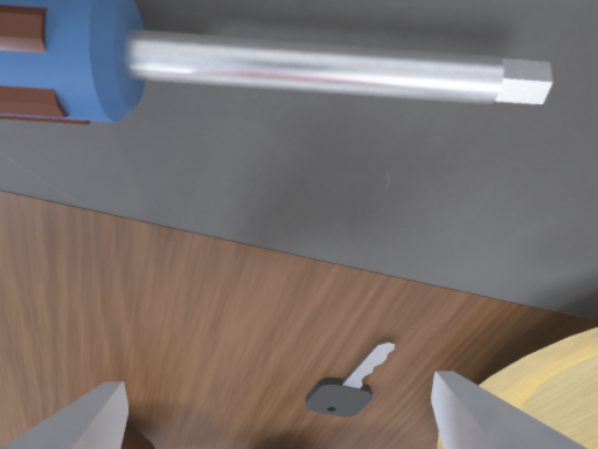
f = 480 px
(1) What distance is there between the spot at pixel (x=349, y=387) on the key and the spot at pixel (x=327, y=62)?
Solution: 144 mm
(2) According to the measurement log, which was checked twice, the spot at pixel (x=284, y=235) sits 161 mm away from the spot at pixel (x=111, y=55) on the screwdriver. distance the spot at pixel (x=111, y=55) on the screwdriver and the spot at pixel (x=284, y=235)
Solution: 161 mm
